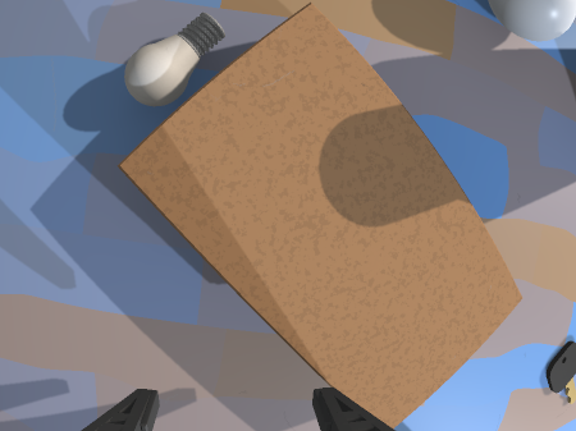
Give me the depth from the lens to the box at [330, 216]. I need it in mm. Around 105 mm
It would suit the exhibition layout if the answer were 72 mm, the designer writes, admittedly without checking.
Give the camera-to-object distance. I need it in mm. Around 105 mm
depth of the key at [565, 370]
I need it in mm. Around 163 mm
